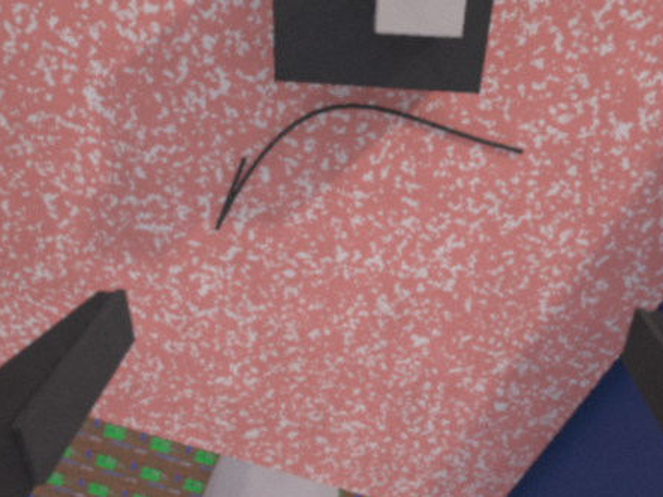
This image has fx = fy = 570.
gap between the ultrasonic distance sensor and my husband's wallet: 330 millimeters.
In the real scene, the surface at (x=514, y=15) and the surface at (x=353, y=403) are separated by 367 millimeters, point to point.
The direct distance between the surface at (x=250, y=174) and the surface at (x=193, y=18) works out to 114 millimeters.
